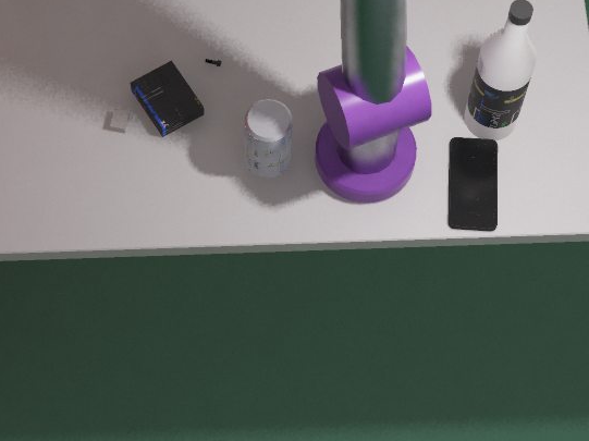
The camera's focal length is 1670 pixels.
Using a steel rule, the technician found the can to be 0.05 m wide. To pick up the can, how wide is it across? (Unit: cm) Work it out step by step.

Real span = 5.0 cm (as stated)
There's nothing to calculate: the width is 5.0 cm.
